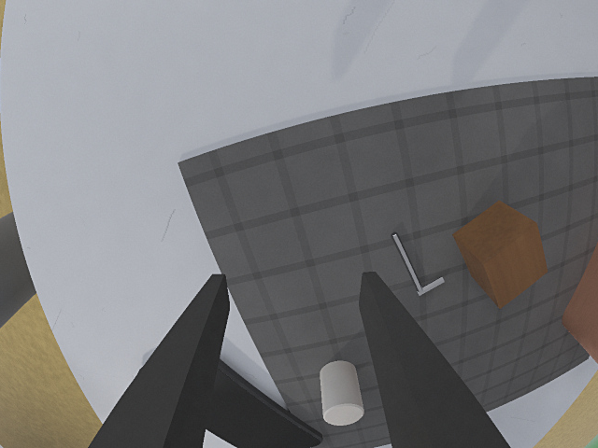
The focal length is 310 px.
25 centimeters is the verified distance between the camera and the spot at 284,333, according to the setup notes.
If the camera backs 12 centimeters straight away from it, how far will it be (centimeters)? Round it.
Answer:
That comes to 37 centimeters.
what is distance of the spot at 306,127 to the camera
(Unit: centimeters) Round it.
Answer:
19 centimeters.
